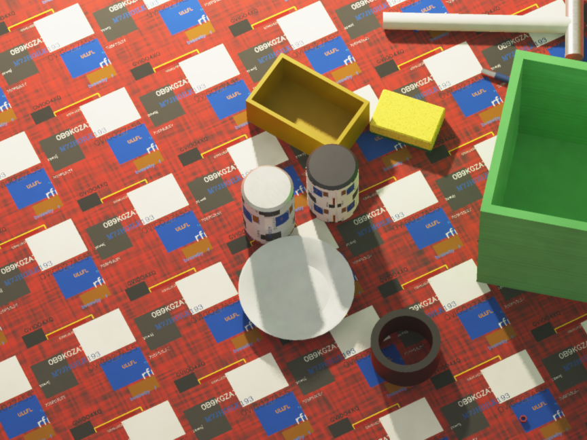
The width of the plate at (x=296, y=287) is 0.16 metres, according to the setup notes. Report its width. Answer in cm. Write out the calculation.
Physical span = 16.0 cm (from the question)
There's nothing to calculate: the width is 16.0 cm.
